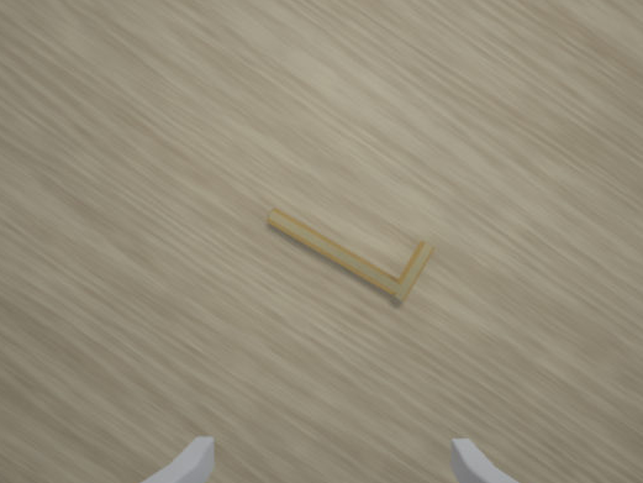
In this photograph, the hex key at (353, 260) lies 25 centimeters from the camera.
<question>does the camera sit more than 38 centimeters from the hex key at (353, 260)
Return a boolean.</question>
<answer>False</answer>
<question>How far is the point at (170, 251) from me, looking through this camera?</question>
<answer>26 centimeters.</answer>
